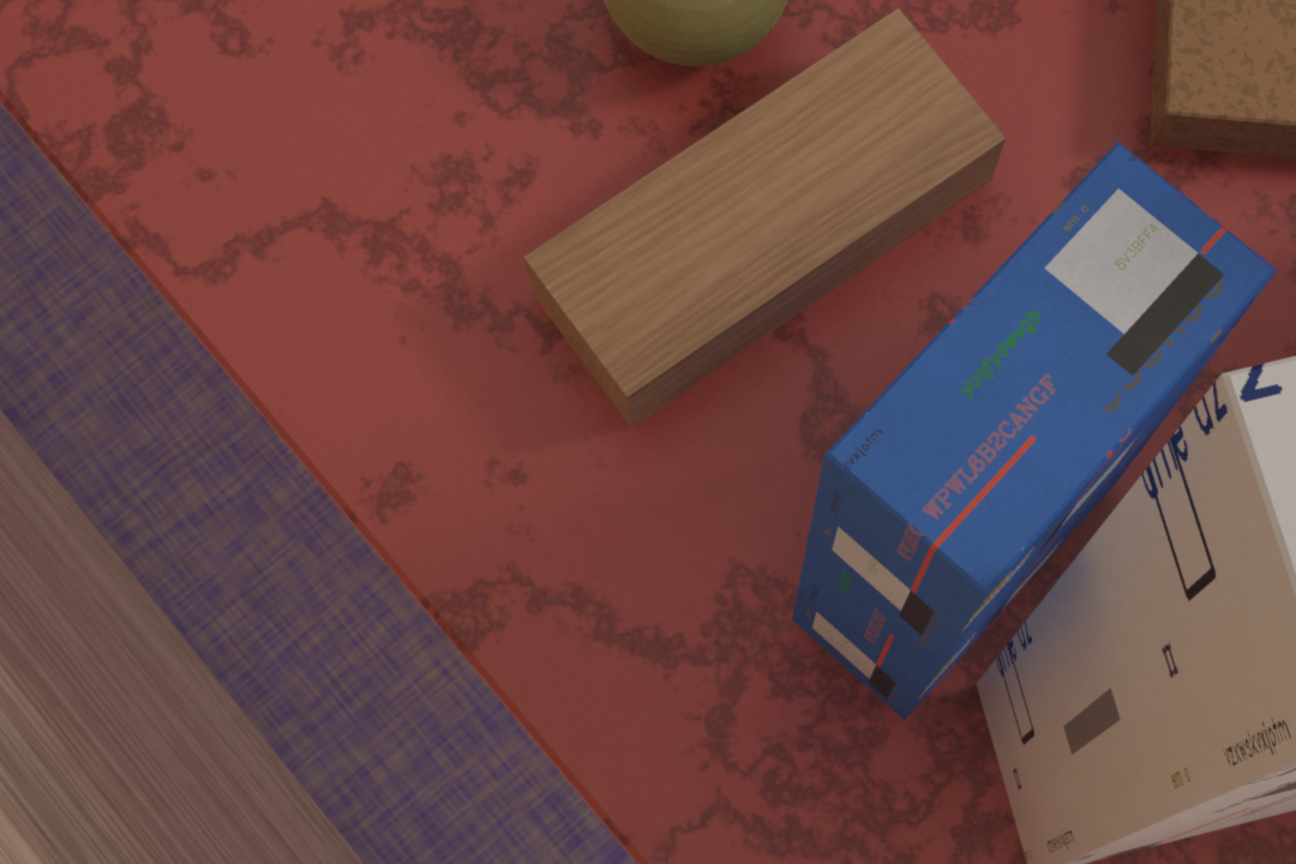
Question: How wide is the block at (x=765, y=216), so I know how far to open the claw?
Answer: 5.6 centimeters.

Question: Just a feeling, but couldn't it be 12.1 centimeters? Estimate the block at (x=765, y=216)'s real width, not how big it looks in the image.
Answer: 5.6 centimeters.

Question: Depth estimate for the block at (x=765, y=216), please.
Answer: 57.2 centimeters.

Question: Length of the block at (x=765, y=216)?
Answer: 13.4 centimeters.

